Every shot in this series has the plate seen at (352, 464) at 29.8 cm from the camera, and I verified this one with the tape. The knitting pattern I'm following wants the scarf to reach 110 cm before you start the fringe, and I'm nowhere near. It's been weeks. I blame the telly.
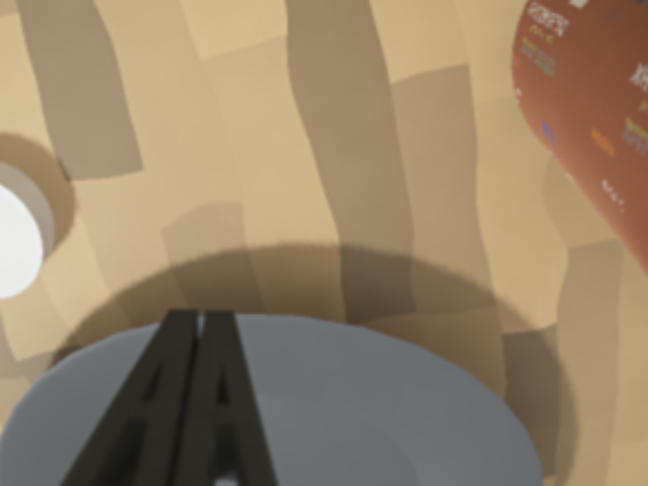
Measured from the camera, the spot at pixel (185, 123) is 22.7 cm away.
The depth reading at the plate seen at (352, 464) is 29.8 cm.
